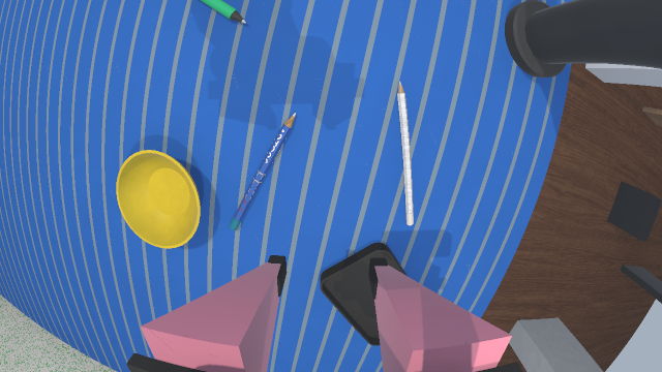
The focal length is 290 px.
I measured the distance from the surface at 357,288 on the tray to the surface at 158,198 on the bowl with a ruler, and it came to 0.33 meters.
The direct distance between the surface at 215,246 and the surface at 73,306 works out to 0.5 meters.
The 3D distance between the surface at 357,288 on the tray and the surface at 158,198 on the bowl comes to 0.33 meters.
